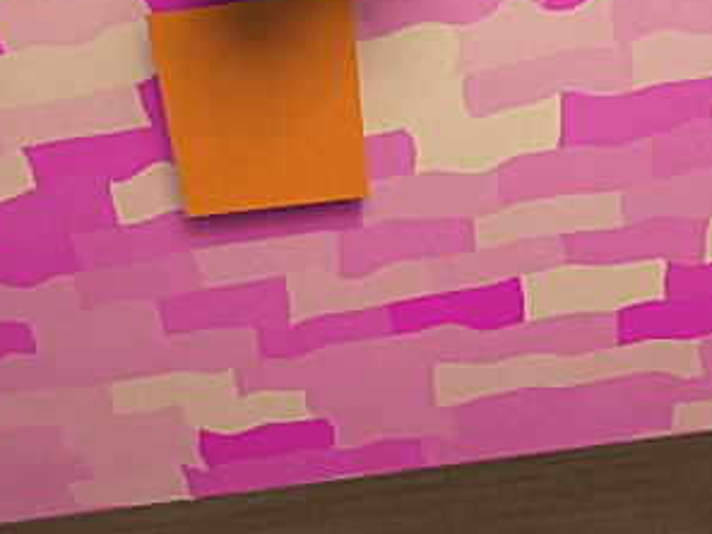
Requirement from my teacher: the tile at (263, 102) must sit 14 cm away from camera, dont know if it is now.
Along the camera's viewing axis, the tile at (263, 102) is 27.2 cm out.
